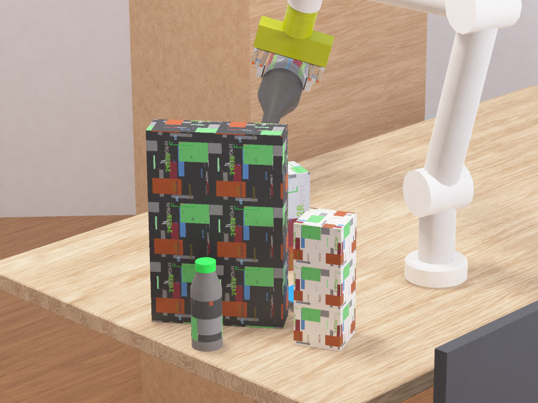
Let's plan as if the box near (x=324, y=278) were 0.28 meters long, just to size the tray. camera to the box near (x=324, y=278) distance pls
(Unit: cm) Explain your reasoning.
Physical span ≈ 20.4 cm
Opposite edges: (323, 348), (325, 209)
Apparent span = sqrt((325 - 323)^2 + (348 - 209)^2) = 139 px
Focal length ≈ 1740 px
Depth = focal length * physical span / apparent span = 1740 * 20.4 / 139 = 255.4 cm
